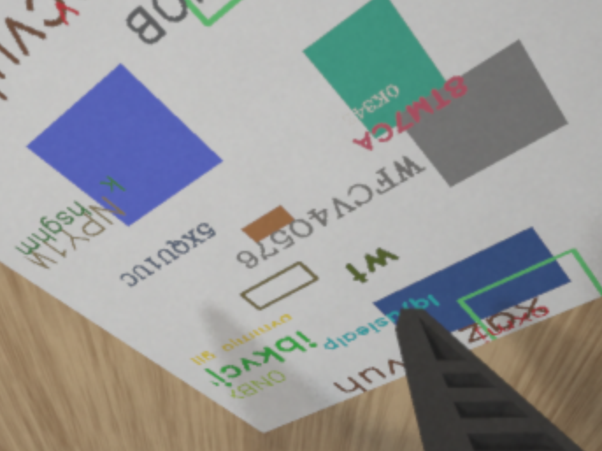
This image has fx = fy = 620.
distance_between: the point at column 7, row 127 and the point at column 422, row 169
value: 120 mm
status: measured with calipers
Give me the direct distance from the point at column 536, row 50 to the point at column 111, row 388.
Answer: 200 mm.
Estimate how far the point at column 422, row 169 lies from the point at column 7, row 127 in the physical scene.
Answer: 120 mm.
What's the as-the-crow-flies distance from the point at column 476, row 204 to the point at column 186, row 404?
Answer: 149 mm.
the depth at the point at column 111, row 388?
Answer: 257 mm.
